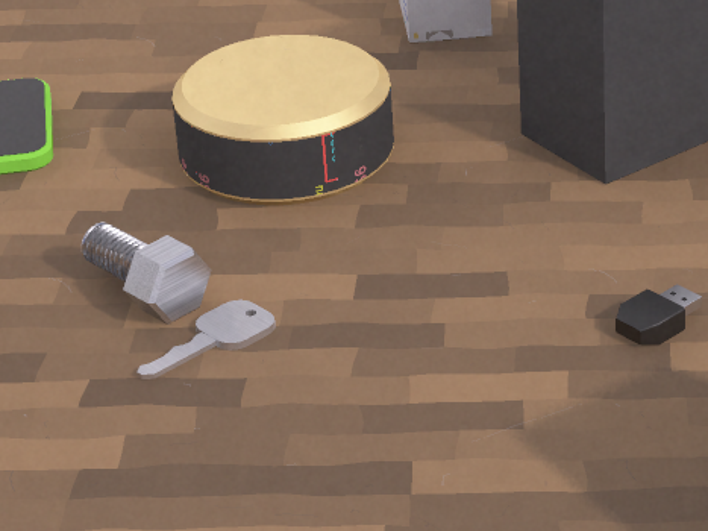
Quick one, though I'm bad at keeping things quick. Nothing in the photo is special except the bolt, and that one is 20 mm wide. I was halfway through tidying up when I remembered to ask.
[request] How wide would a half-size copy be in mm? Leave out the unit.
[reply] 10
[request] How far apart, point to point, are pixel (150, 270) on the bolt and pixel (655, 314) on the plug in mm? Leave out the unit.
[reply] 163
